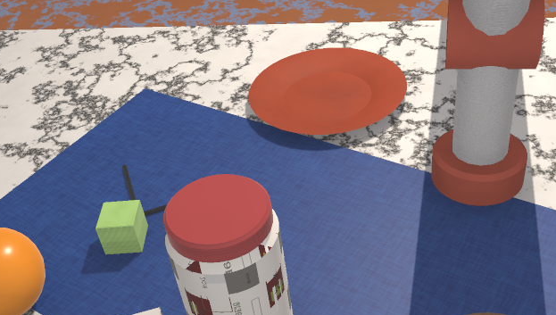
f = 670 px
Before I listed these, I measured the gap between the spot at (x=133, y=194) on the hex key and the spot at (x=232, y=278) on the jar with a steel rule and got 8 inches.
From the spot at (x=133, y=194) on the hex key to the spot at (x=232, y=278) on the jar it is 8 inches.
